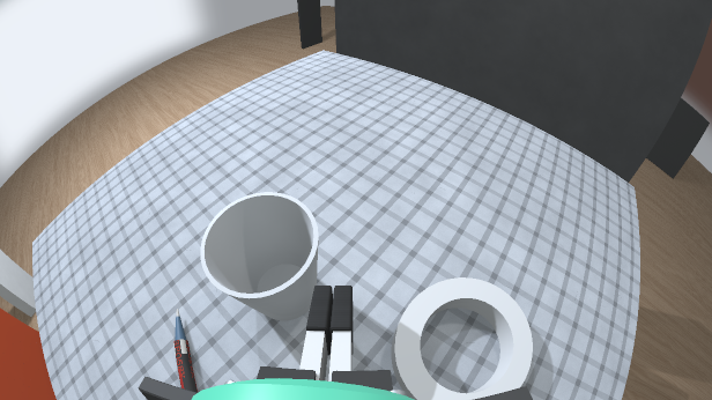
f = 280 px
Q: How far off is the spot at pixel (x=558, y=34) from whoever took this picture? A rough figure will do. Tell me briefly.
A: Close to 32cm.
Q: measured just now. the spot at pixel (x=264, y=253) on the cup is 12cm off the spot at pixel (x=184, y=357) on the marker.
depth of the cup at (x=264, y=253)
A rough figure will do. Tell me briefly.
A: 23cm from the camera.
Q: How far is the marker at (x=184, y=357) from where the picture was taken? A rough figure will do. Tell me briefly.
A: Depth: 18cm.
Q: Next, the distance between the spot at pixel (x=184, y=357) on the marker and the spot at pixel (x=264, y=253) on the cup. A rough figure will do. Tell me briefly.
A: Straight line: 12cm.
